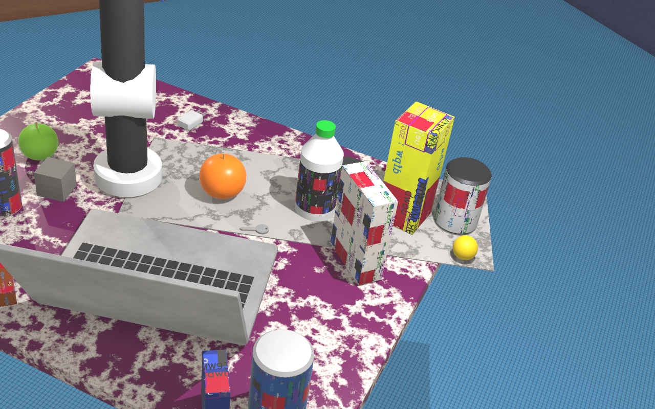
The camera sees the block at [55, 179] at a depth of 1.281 m.
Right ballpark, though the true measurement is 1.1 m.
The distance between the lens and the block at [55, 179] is 1.1 m.
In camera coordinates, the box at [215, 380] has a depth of 0.824 m.
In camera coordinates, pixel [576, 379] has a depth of 1.913 m.
